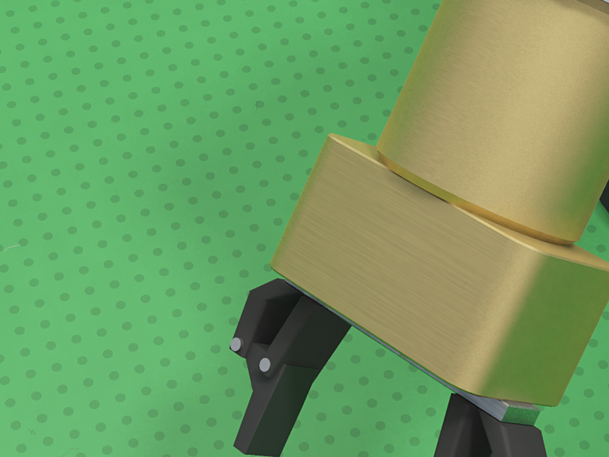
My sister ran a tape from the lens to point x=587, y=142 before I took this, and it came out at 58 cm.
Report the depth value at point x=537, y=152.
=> The z-distance from the camera to point x=537, y=152 is 57.5 cm.
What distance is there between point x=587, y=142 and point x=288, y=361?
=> The segment joining point x=587, y=142 and point x=288, y=361 has a length of 13.9 cm.
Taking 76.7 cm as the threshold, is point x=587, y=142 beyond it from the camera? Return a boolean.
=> false
